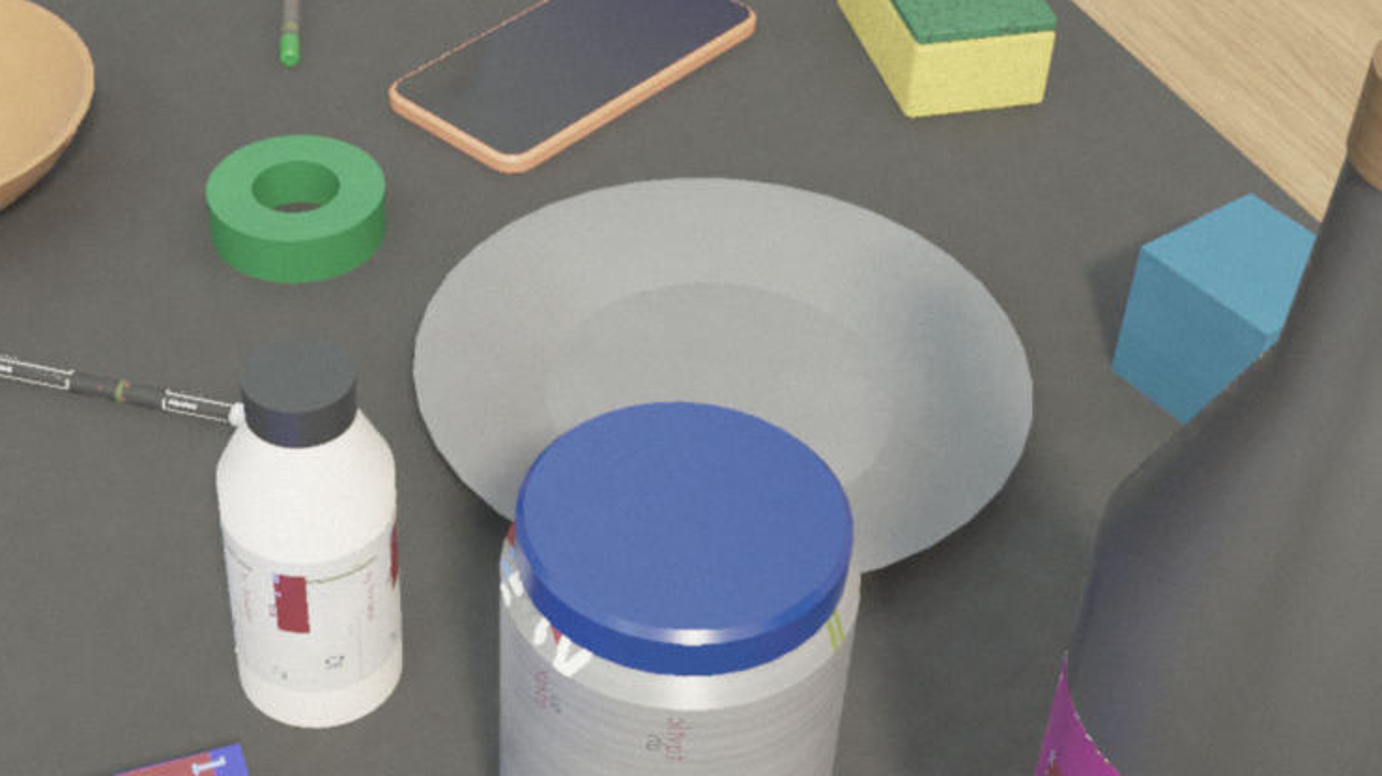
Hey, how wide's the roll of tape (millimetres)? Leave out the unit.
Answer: 63
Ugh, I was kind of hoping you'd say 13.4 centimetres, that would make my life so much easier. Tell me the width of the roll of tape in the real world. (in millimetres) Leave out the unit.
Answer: 63
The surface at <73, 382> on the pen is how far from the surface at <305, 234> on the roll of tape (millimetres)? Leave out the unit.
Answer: 98
